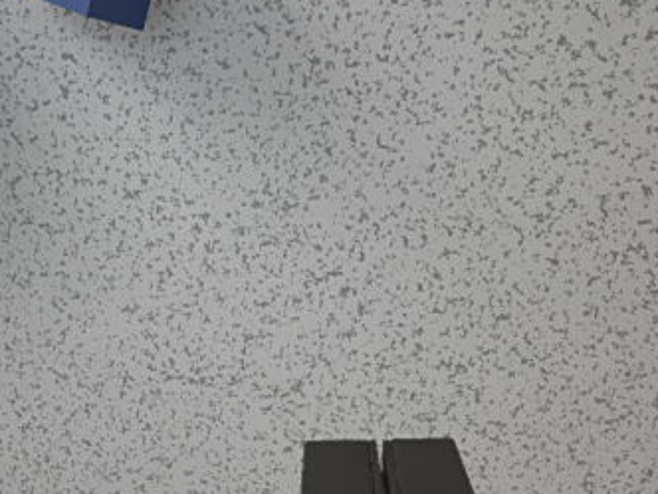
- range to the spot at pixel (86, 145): 34.5 centimetres
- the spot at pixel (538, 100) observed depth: 31.2 centimetres
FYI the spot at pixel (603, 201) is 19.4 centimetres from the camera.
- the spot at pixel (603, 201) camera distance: 19.4 centimetres
